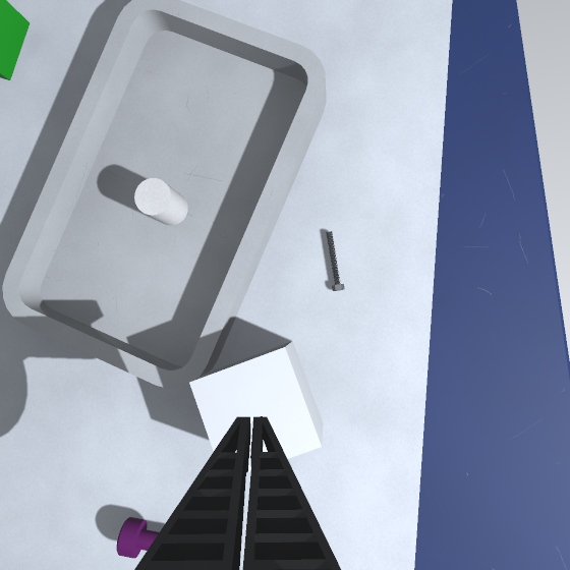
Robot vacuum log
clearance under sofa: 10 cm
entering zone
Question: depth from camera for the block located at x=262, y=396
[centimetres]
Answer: Roughly 18.4 cm.

